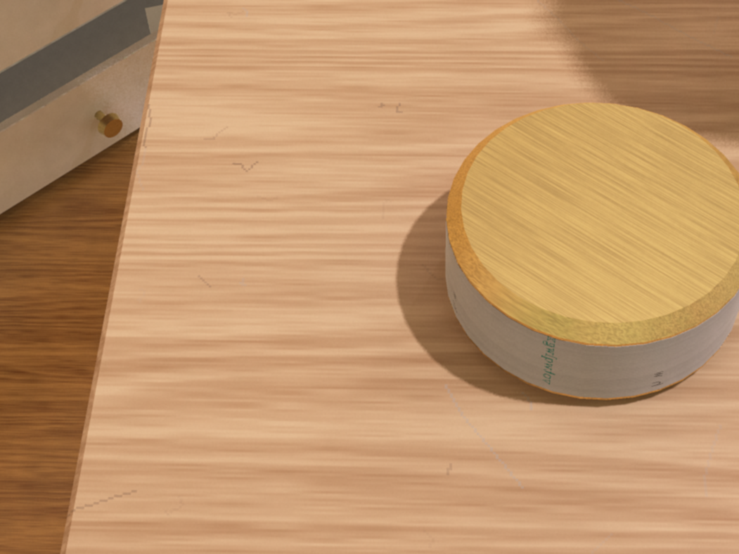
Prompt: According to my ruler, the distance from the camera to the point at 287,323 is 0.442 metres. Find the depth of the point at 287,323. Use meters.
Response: 0.442 m

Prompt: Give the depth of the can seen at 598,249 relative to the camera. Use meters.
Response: Roughly 0.407 m

